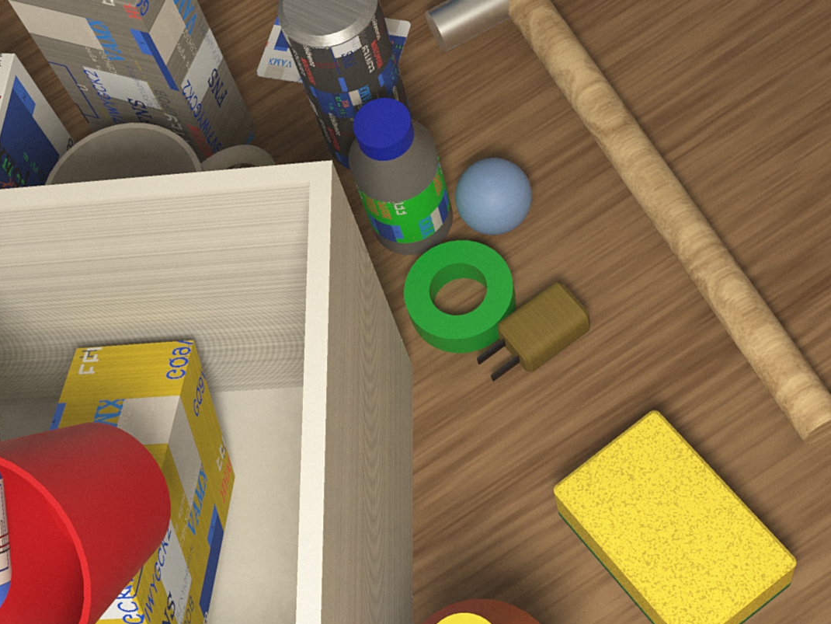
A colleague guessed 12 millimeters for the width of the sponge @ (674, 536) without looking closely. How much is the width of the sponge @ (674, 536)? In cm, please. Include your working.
Distance ≈ 73.2 cm
Edges: (617, 583), (728, 487)
Size in the image = √((728 − 617)² + (583 − 487)²) = 147 px
Focal length ≈ 1500 px
Physical size = distance × size in the image ÷ focal length = 73.2 × 147 ÷ 1500 = 7.2 cm
